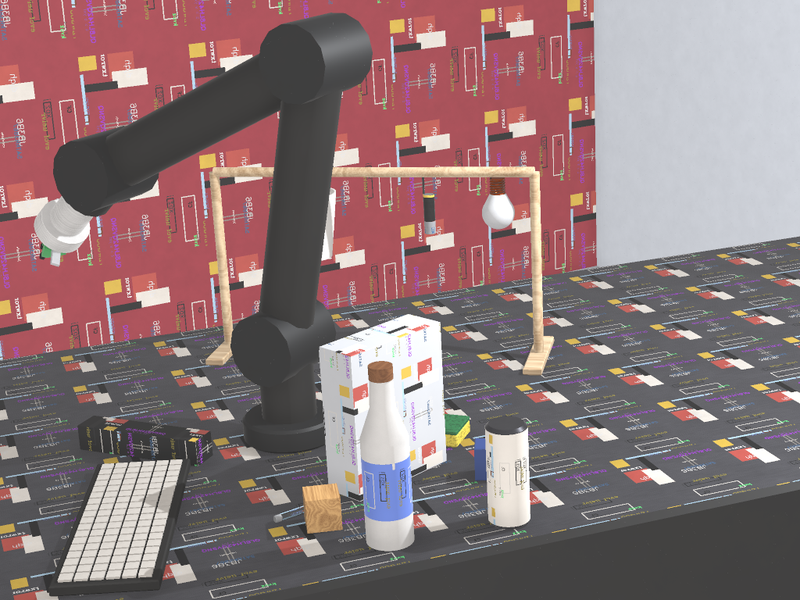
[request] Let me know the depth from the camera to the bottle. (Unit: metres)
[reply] 1.8 m.
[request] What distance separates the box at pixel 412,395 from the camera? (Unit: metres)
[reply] 2 m.
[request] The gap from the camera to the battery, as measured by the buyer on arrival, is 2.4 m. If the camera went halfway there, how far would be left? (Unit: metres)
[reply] 1.2 m.
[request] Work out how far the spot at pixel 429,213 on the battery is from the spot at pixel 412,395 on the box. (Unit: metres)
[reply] 0.5 m.
